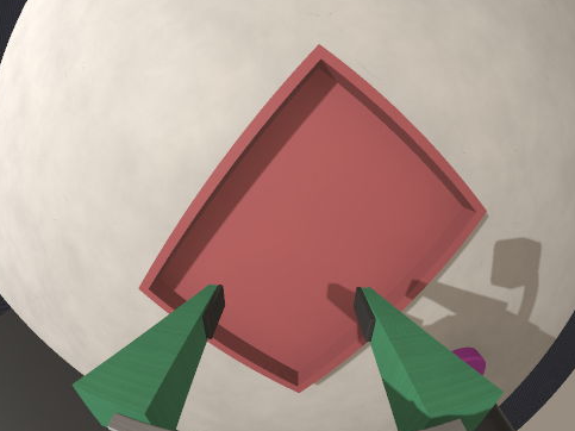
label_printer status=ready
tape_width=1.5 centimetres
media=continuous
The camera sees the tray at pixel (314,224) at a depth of 18.6 centimetres.
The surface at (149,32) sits 15.6 centimetres from the camera.
